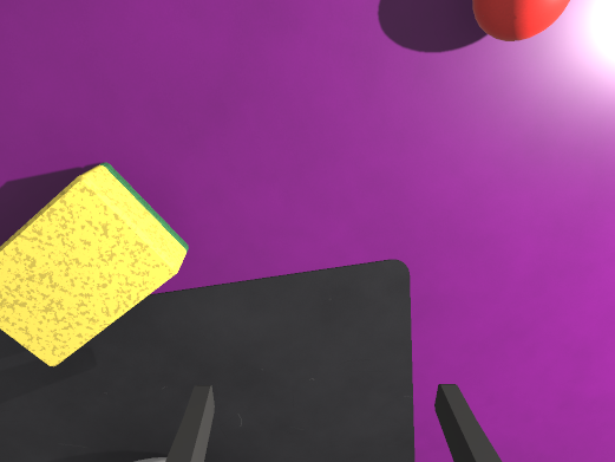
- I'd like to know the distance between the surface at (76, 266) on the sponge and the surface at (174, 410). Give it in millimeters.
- 139 mm
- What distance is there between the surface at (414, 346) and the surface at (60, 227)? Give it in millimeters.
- 229 mm
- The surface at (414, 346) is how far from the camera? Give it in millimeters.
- 283 mm
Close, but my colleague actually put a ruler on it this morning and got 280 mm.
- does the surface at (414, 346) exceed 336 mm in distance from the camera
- No
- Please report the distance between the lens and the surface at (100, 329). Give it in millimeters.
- 219 mm
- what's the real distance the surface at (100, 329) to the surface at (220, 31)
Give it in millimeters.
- 168 mm
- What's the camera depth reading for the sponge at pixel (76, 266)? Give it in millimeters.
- 204 mm
